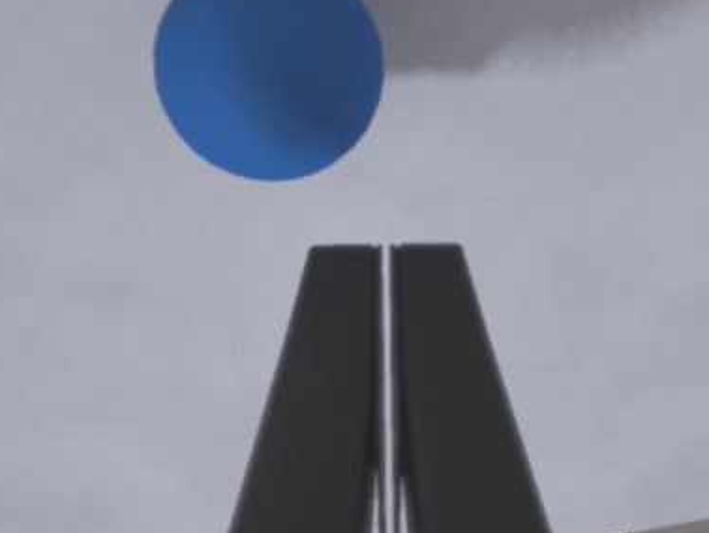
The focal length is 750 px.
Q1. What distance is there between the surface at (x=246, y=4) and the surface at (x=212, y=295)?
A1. 10.3 centimeters.

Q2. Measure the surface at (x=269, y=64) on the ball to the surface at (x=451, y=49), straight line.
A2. 5.2 centimeters.

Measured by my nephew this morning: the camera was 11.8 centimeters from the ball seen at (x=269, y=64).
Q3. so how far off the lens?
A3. 11.8 centimeters.

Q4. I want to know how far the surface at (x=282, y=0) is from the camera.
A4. 11.9 centimeters.

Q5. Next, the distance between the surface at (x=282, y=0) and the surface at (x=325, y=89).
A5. 1.5 centimeters.

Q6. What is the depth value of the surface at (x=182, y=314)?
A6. 21.6 centimeters.

